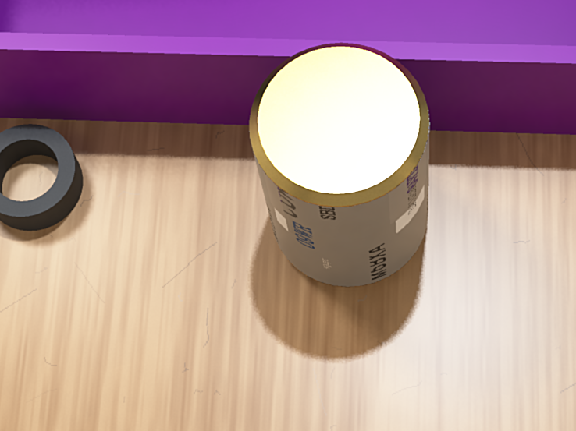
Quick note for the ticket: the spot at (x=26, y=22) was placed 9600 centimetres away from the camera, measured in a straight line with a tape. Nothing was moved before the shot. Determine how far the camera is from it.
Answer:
Roughly 76.8 centimetres. The 9600 centimetres figure must have the wrong number or unit.
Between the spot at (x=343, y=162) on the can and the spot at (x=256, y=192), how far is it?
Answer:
about 12.4 centimetres
